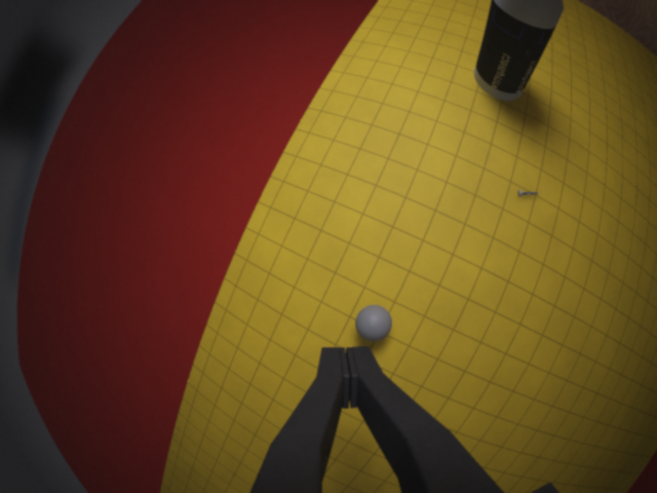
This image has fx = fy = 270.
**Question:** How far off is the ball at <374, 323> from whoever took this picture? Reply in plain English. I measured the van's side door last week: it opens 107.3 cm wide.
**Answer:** The ball at <374, 323> has a depth from the camera of 22 cm.

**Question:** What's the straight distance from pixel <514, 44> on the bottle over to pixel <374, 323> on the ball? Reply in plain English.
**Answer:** Between pixel <514, 44> on the bottle and pixel <374, 323> on the ball, the distance is 29.1 cm.

